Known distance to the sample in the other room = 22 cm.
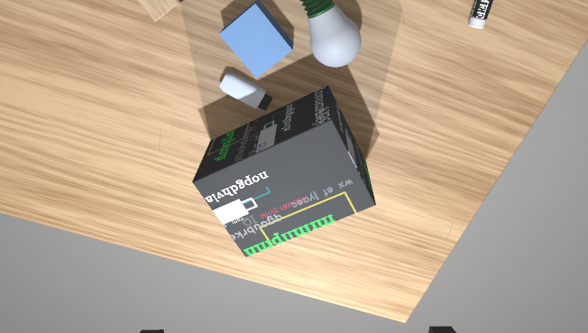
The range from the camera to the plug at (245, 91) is 42.8 cm.
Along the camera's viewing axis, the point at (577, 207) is 140.7 cm out.
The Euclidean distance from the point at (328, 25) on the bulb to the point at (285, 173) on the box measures 12.8 cm.
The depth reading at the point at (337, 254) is 53.4 cm.
